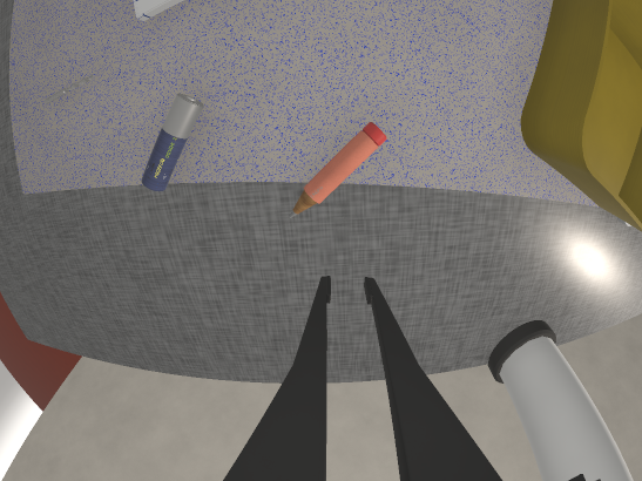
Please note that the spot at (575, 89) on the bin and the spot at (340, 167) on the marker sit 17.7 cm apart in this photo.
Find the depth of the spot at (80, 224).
23.1 cm
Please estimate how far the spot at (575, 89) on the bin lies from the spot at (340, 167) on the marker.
17.7 cm
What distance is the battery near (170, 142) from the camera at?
17.9 cm
